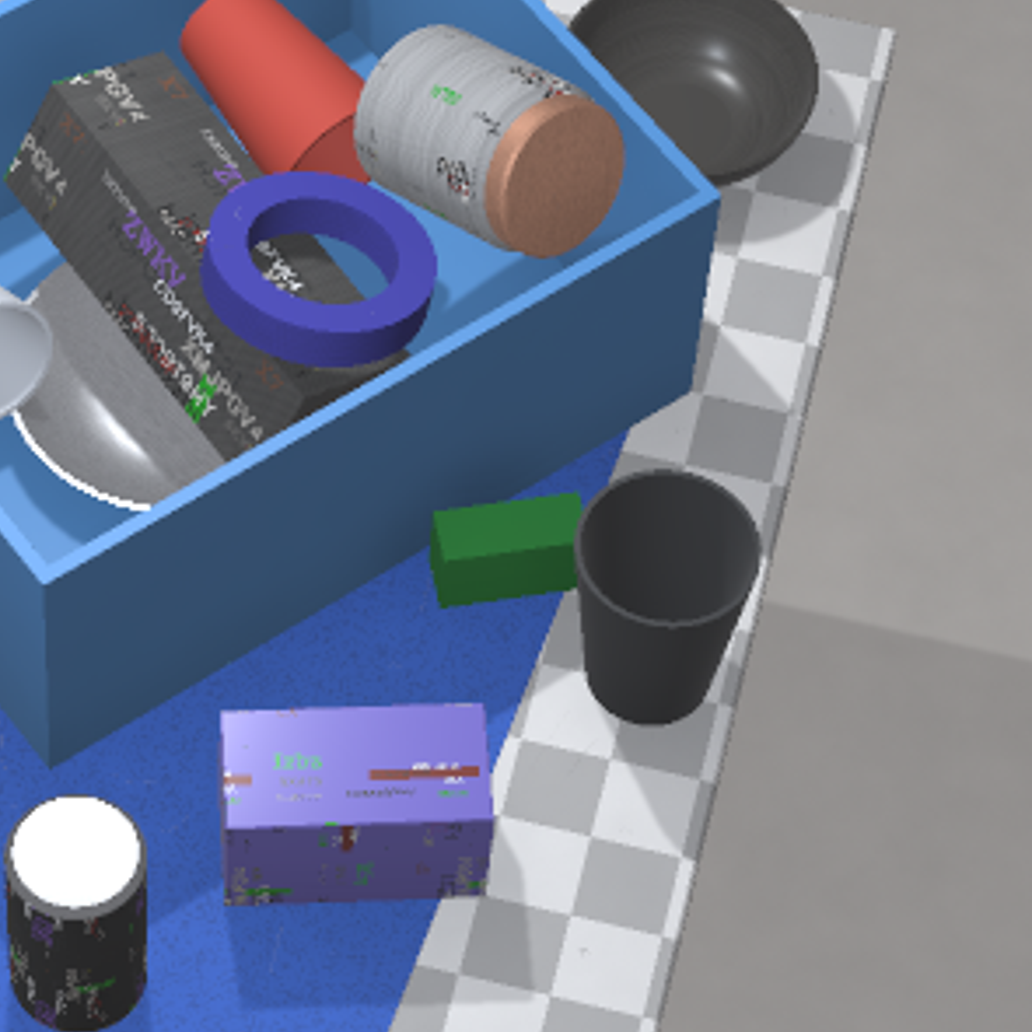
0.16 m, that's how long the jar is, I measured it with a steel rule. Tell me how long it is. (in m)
0.16
